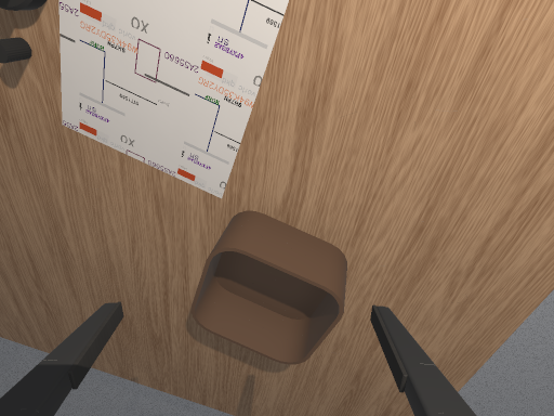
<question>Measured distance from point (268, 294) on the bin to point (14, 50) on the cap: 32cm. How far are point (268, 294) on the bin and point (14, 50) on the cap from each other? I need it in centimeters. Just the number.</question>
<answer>32</answer>
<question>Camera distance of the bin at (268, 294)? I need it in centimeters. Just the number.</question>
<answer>36.7</answer>
